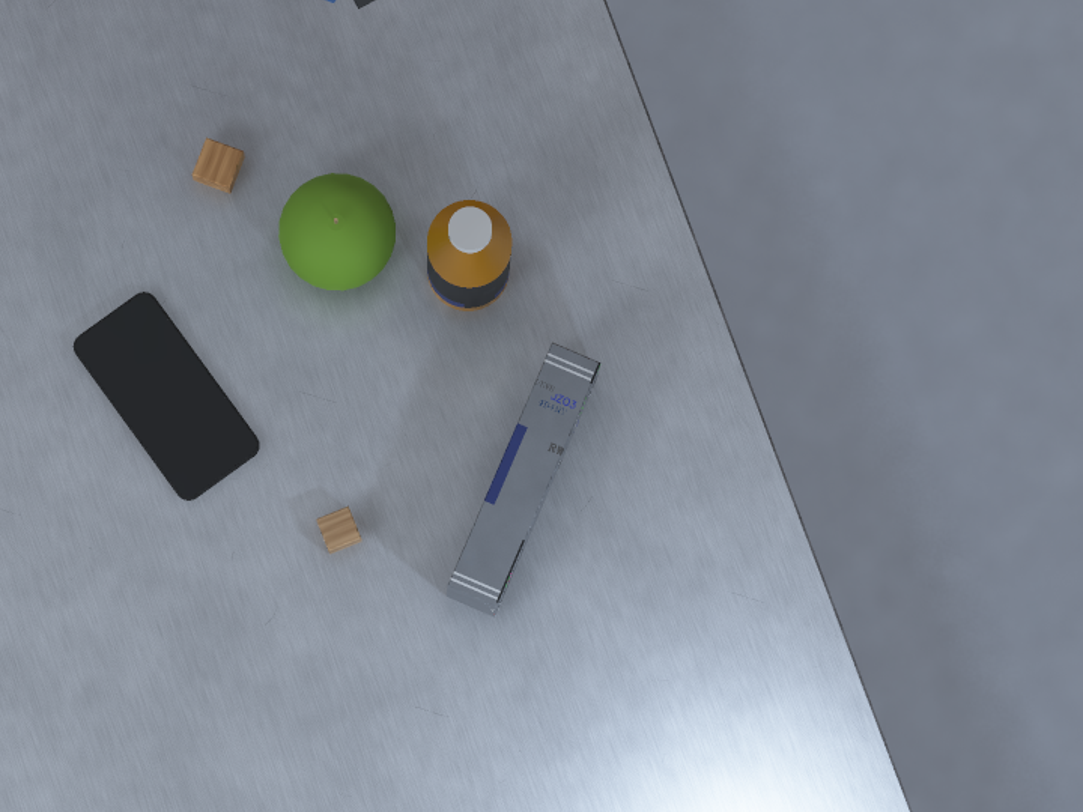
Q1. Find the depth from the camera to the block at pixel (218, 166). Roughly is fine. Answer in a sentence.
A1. The z-distance from the camera to the block at pixel (218, 166) is 317 centimetres.

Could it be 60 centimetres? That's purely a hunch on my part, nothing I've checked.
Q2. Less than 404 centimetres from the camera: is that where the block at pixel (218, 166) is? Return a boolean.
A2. true

